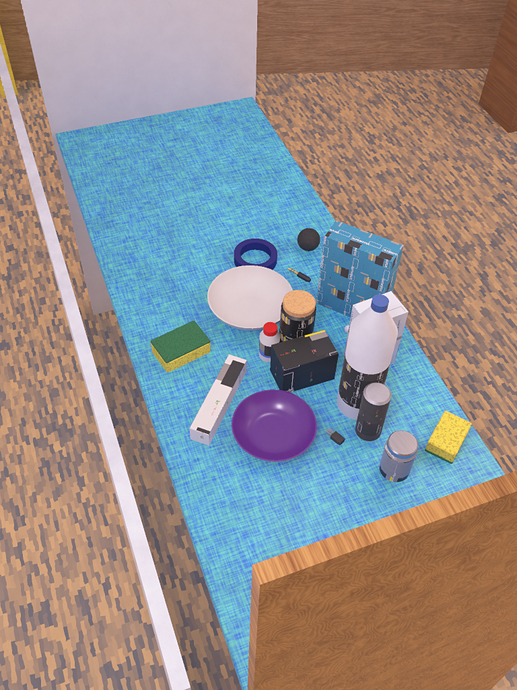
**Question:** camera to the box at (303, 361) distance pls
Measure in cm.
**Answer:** 145.5 cm

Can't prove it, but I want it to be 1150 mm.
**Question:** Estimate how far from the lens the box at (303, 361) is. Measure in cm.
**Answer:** 145.5 cm

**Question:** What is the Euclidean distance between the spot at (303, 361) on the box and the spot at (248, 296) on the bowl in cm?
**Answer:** 29.4 cm

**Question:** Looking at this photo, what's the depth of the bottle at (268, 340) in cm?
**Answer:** 151.2 cm

